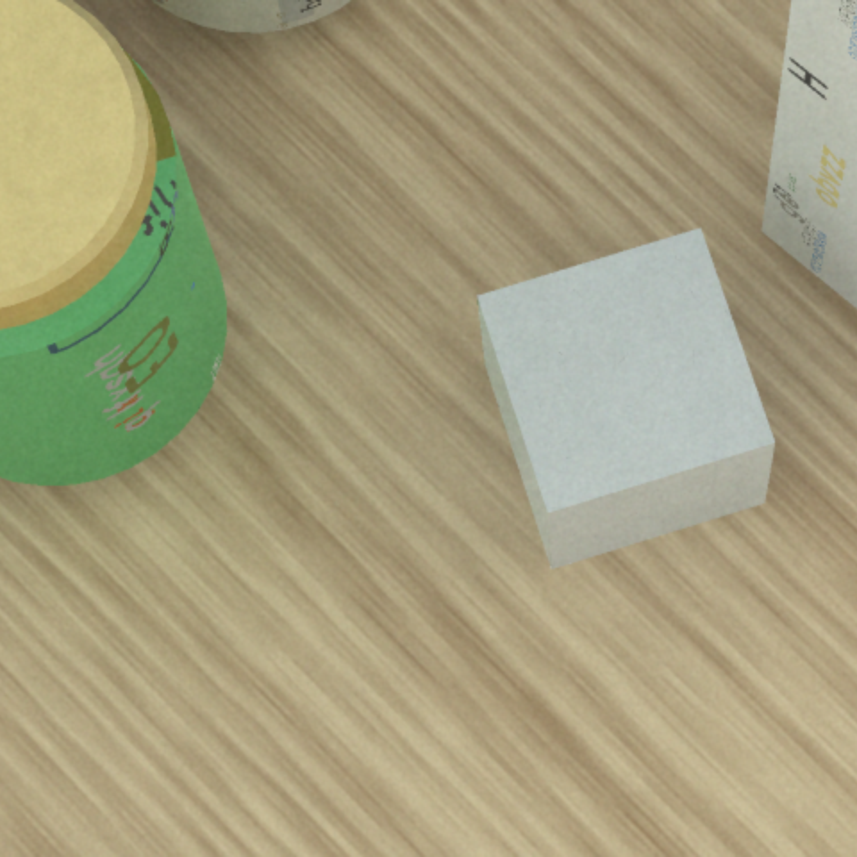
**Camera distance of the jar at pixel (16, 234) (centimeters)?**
59.5 centimeters

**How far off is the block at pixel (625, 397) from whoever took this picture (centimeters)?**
65.7 centimeters

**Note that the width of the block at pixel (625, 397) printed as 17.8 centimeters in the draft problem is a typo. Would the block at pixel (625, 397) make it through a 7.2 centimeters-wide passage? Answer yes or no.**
yes

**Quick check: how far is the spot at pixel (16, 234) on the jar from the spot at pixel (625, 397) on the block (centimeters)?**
12.5 centimeters

